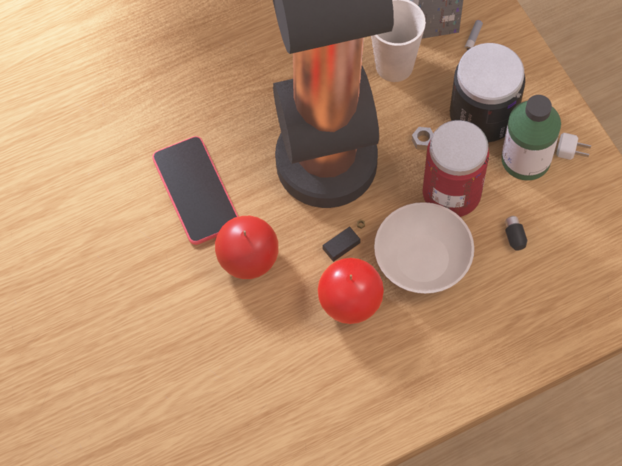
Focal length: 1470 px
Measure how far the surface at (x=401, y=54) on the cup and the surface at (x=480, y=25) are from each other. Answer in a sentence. It comes to 0.16 m.
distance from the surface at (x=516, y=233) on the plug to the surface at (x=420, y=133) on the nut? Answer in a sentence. That's roughly 0.19 m.
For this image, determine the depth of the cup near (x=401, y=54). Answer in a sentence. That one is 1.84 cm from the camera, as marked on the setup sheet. About 1.84 m, going by the photo. Is 1.84 cm a typo?
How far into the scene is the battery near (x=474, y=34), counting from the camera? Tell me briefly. Approximately 1.93 m.
